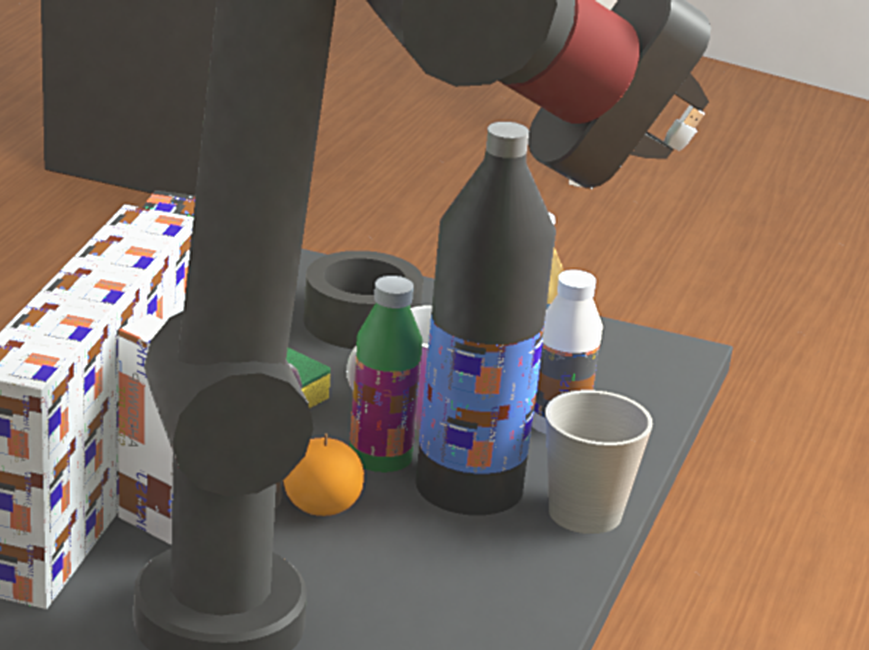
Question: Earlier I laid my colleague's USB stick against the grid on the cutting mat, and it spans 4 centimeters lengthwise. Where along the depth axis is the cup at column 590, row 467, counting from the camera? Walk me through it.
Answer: True size: about 11.3 cm
Edges: (598, 391), (598, 532)
Apparent size = 532 - 391 = 141 px
Focal length: about 1980 px
Distance from the camera = focal length * true size / apparent size = 1980 * 11.3 / 141 = 158.7 cm
